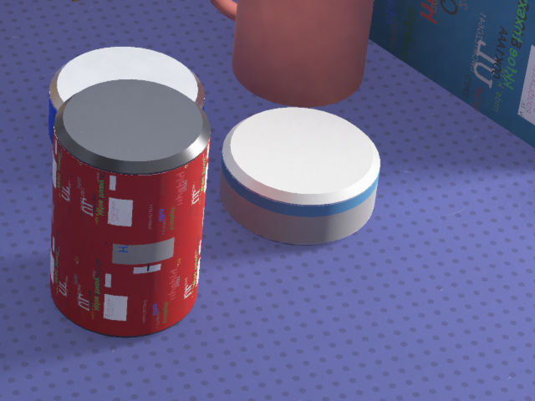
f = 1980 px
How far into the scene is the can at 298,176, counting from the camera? approx. 1043 mm
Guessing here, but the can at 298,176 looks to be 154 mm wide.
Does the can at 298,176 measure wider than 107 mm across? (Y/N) N
